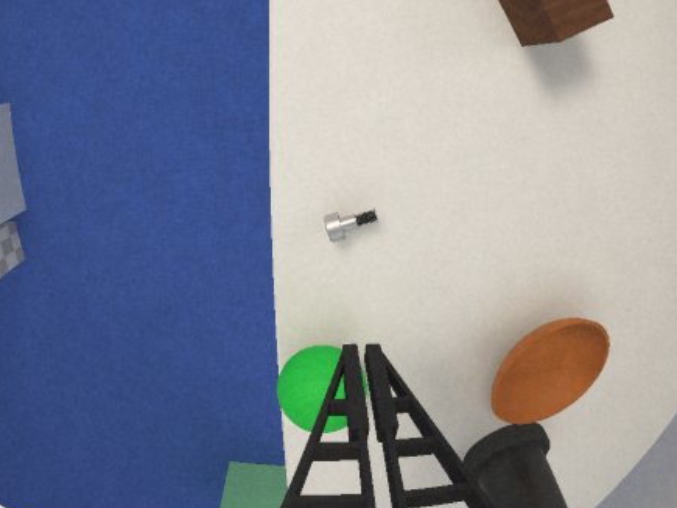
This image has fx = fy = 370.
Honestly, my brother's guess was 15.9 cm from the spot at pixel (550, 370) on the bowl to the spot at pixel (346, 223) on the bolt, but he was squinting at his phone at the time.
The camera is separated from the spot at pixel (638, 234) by 21.5 cm.
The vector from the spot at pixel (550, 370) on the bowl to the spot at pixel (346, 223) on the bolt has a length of 21.5 cm.
